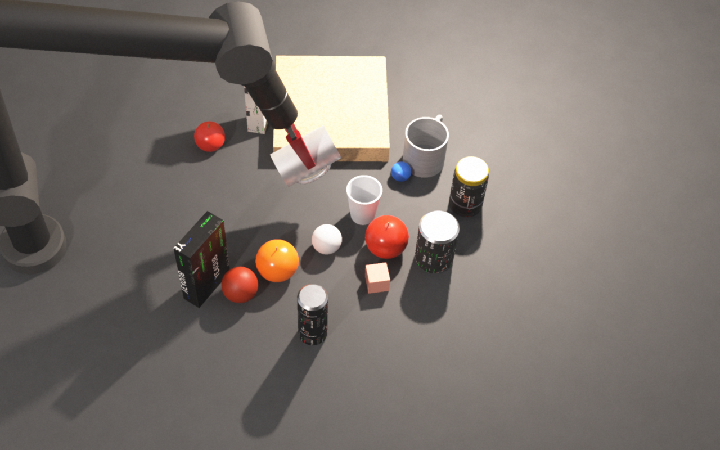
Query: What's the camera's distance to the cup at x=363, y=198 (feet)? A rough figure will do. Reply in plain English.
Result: It's roughly 7 ft from the lens.
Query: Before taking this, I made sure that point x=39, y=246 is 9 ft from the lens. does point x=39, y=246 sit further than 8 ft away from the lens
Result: yes
